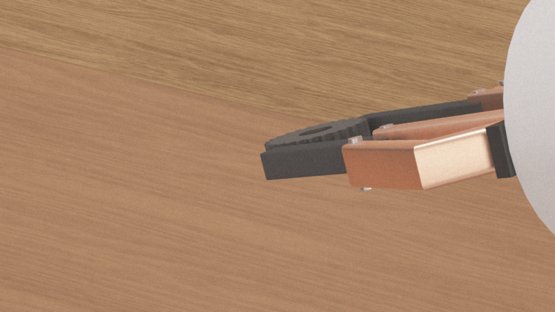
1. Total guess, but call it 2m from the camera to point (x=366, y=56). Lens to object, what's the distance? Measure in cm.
192.6
